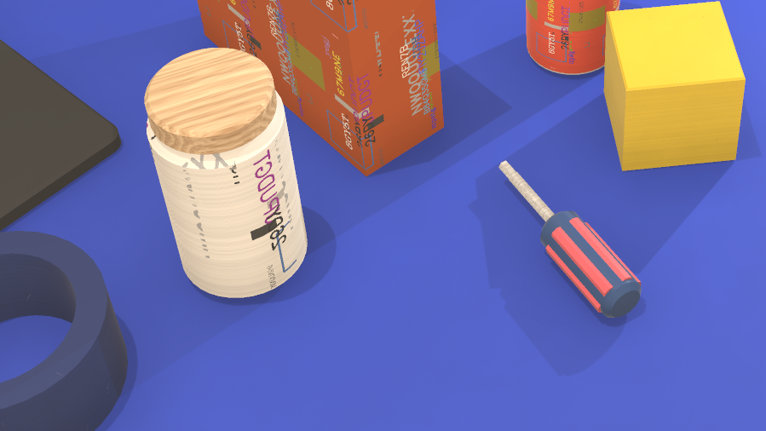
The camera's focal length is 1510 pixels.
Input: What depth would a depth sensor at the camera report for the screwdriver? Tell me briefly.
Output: Looks like 738 mm.
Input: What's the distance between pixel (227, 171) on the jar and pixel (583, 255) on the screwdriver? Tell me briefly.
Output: Around 179 mm.
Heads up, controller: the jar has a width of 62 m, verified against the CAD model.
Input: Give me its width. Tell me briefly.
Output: I think there's been a mix-up: it looks like 62 mm, not 62 m.
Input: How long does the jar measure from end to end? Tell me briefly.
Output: around 127 mm
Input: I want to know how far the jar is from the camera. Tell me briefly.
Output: Maybe 684 mm.
